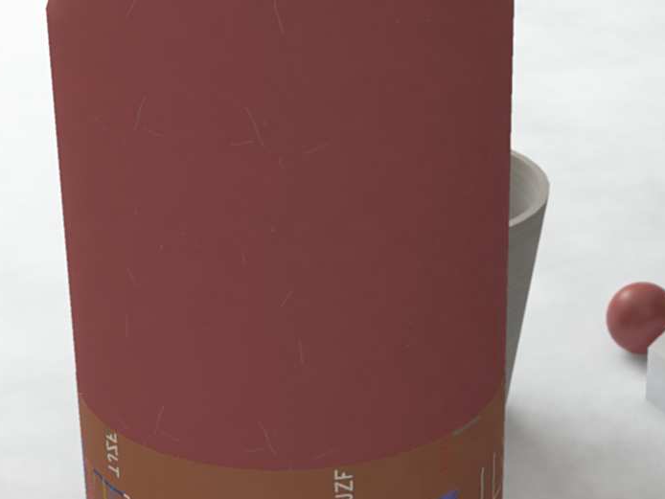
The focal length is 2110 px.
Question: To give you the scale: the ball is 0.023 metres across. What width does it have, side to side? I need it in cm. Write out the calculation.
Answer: True size = 2.3 cm (as stated)
So the width is 2.3 cm.
